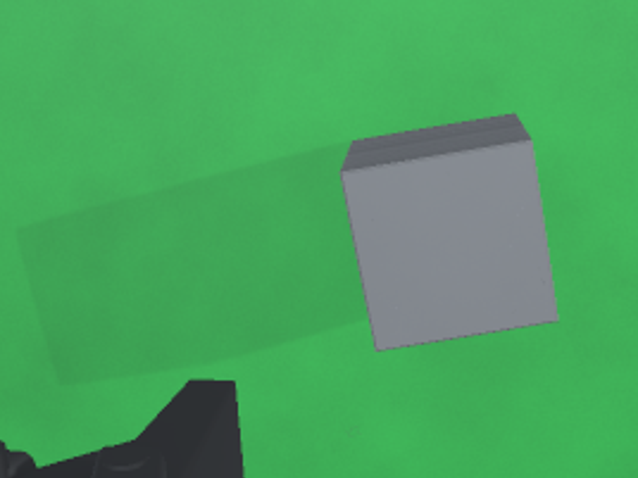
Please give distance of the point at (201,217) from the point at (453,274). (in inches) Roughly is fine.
Approx. 3 inches

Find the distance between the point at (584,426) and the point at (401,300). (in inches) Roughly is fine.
Approx. 3 inches

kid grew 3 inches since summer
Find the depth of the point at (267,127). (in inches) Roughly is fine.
Approx. 10 inches

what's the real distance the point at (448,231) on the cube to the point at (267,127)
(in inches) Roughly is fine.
Approx. 2 inches

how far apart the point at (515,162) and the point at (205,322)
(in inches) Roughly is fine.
Approx. 4 inches

